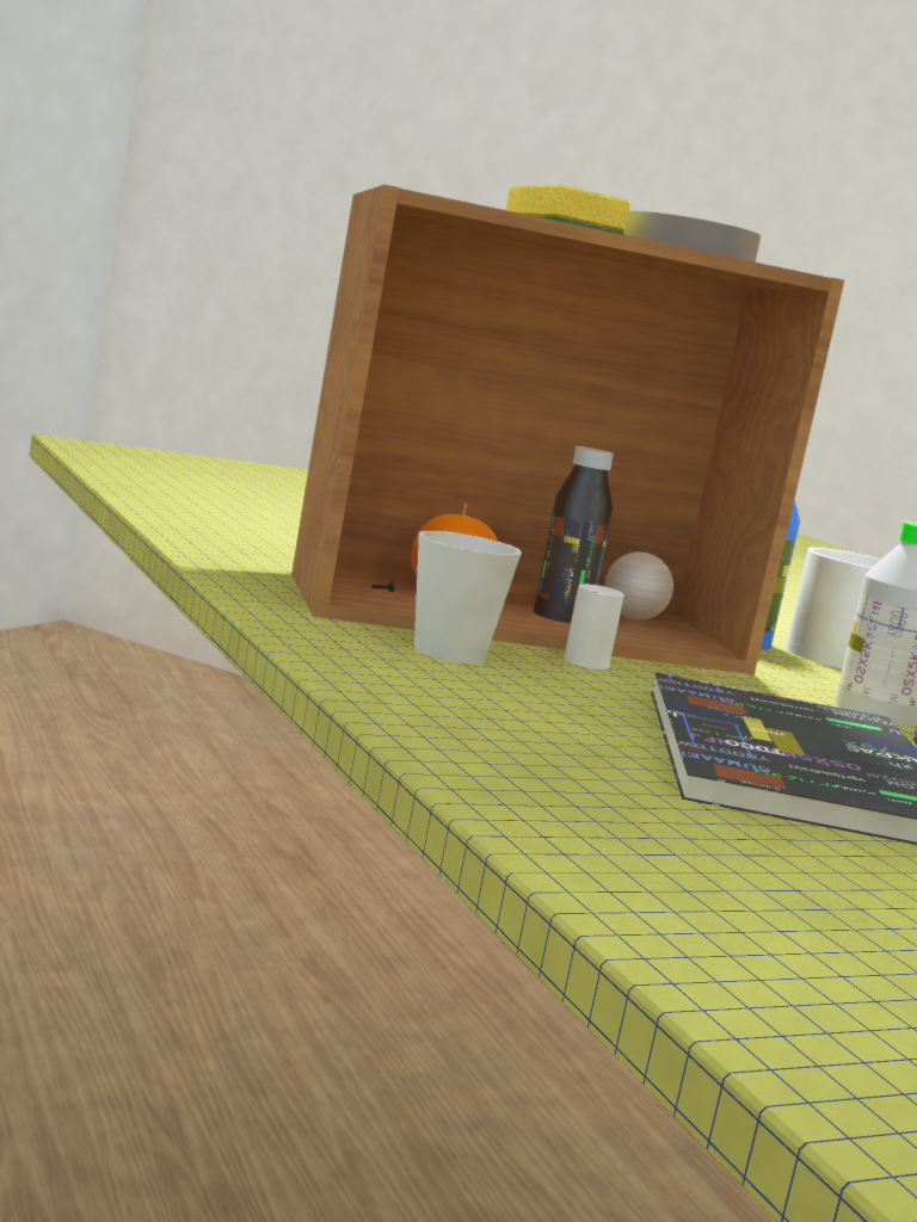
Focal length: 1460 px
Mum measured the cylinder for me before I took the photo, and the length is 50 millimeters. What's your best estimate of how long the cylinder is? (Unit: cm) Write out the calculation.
True size ≈ 5.0 cm (given)
There's nothing to calculate: the length is 5.0 cm.
